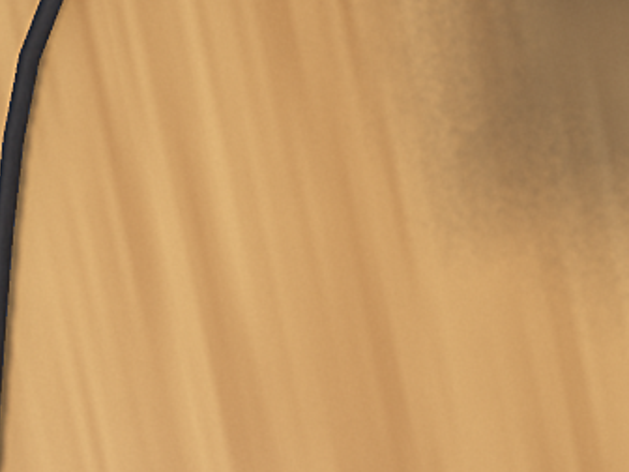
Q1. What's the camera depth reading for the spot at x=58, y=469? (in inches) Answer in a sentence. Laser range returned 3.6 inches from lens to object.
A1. The camera depth at the spot at x=58, y=469 is 3.6 inches.

